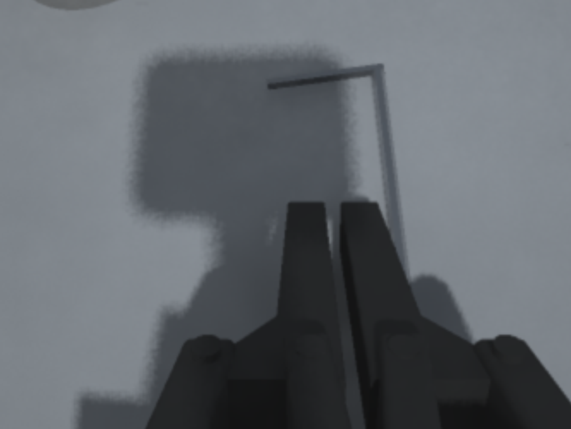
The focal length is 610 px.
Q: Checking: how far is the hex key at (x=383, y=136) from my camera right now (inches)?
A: 5.8
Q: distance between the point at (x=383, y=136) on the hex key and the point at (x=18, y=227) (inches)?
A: 3.8
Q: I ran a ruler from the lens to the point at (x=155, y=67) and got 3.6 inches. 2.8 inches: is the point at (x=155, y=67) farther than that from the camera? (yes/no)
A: Yes.
